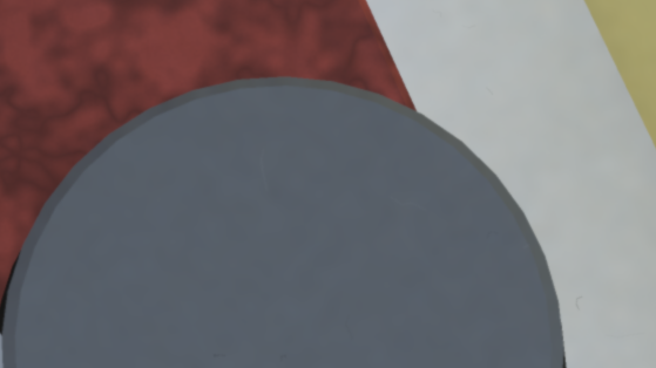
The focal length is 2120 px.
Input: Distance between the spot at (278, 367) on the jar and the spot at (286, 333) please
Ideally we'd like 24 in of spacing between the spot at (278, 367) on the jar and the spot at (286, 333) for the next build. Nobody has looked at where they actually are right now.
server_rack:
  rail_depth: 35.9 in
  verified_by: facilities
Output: About 0.2 in
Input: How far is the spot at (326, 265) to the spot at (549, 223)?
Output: About 41.3 in
